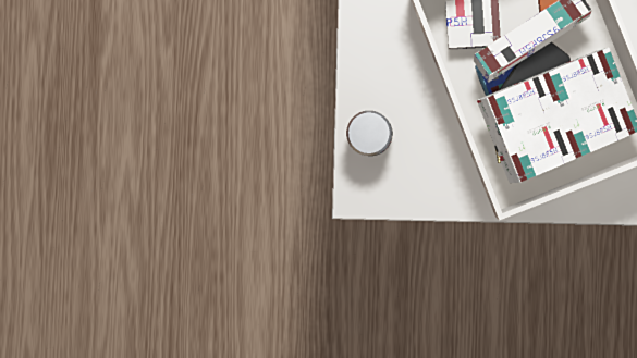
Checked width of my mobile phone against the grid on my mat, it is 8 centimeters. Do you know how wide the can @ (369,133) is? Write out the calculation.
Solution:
Depth ~ 293.6 cm
Endpoints: (346, 132), (392, 132)
Size in the image = 392 - 346 = 46 px
Focal length ~ 1810 px
Actual size = depth * size in the image / focal length = 293.6 * 46 / 1810 = 7.5 cm
